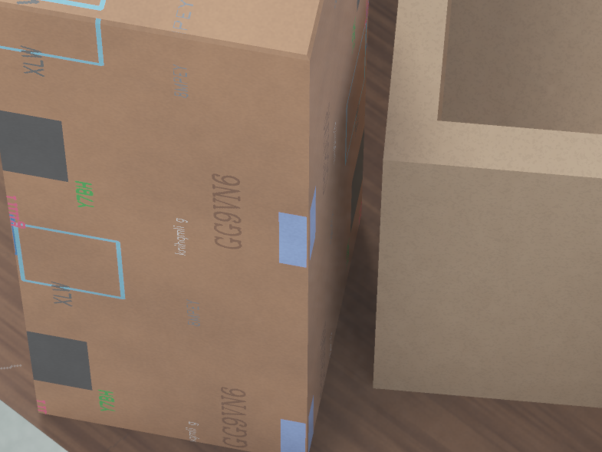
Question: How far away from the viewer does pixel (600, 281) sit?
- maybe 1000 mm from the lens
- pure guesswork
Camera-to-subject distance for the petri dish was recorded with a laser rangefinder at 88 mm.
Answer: 860 mm.

